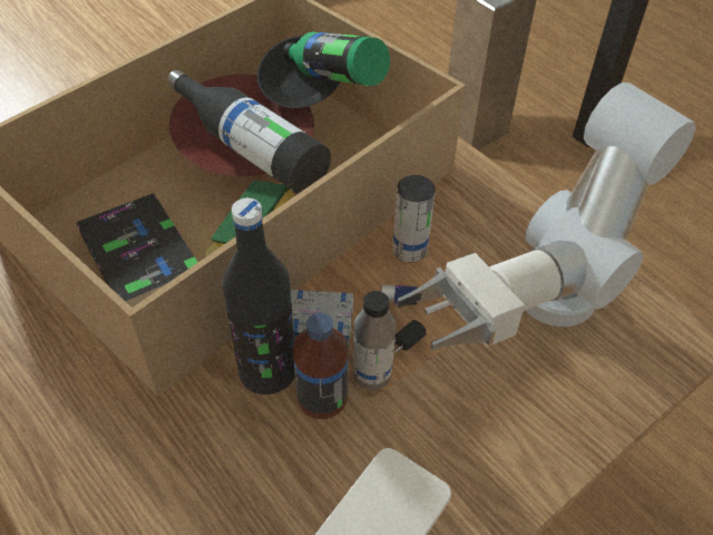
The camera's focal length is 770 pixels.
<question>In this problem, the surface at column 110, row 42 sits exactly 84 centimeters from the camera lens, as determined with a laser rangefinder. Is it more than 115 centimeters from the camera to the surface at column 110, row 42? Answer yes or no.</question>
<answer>No</answer>
